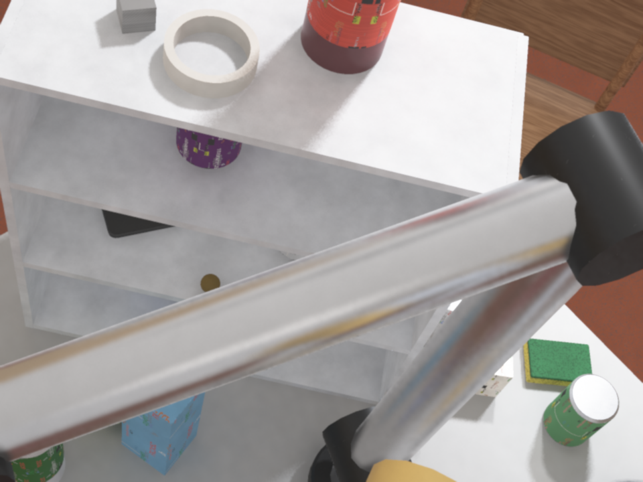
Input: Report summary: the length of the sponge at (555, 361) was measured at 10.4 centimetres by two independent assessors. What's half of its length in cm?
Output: That comes to 5.2 centimetres.
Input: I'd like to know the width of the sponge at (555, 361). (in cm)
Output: 6.8 centimetres wide.
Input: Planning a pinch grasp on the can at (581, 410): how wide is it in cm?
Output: 7.1 centimetres
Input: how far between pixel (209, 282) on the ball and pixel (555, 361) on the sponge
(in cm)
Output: It comes to 57.8 centimetres.
